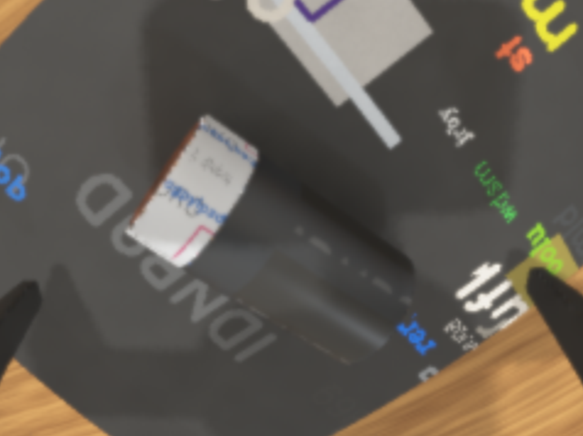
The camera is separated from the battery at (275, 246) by 0.086 m.
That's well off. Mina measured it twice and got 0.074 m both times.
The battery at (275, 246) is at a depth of 0.074 m.
